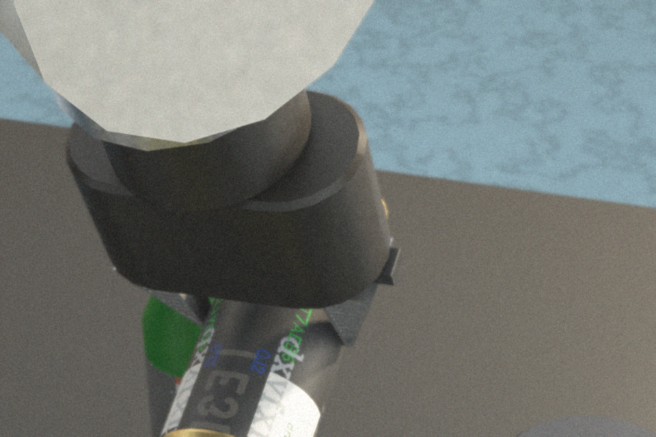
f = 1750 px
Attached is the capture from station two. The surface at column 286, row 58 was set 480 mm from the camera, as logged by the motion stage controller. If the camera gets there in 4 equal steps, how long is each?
120 mm
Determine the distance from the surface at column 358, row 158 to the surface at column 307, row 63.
About 85 mm
